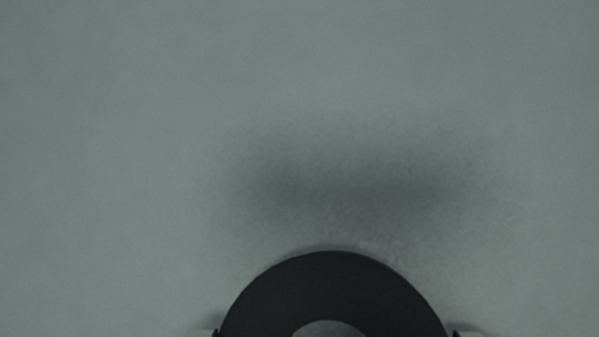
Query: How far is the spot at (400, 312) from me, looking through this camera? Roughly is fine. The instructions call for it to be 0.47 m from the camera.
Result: 0.12 m
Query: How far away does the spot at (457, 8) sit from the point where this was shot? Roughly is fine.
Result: 0.15 m
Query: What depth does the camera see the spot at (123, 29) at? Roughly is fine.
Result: 0.17 m
